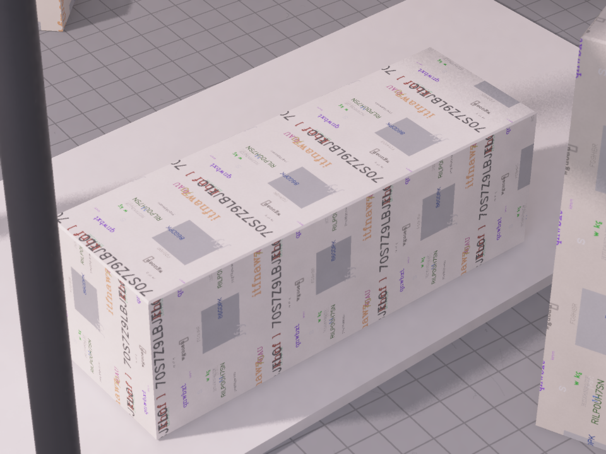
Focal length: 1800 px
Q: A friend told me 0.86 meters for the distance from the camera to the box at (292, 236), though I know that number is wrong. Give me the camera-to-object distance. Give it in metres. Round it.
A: ~0.69 meters.
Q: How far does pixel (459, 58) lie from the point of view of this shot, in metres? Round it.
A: ~0.92 meters.
